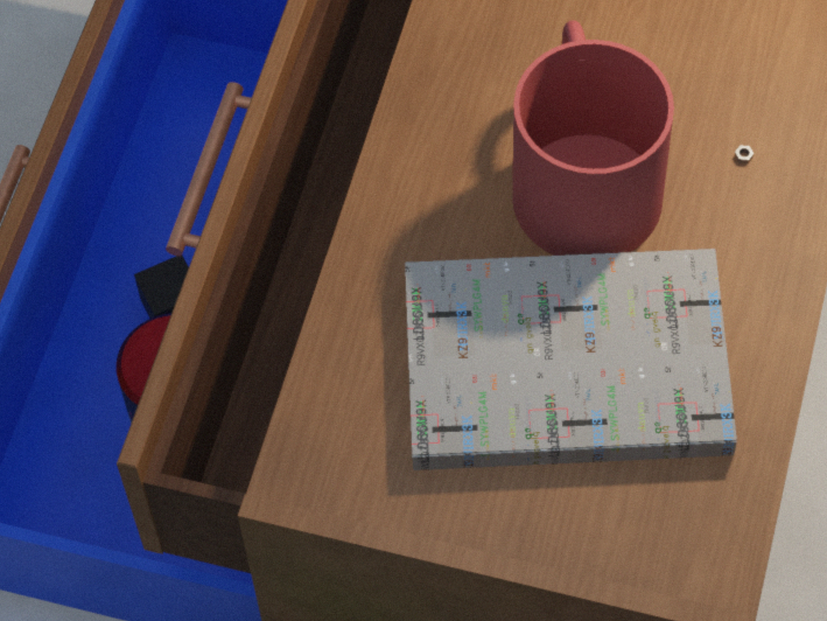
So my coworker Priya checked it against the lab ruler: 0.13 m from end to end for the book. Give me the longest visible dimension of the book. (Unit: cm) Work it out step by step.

Physical size ≈ 13.0 cm, as given
No estimate is needed, so the answer is 13.0 cm.
